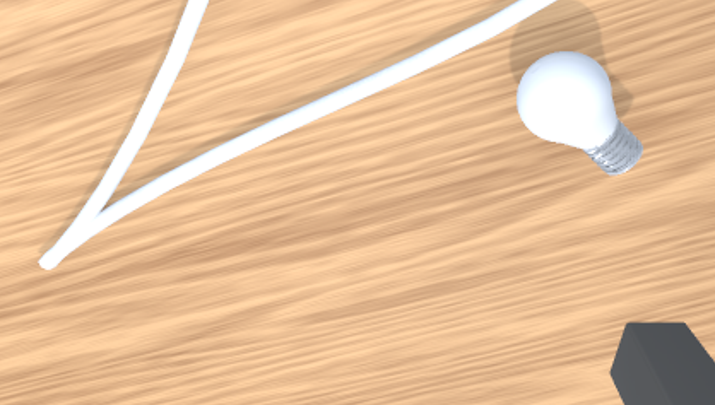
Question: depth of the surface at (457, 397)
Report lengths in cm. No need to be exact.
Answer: 35

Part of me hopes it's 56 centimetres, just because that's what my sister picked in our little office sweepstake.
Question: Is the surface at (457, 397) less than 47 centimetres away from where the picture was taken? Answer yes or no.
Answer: Yes

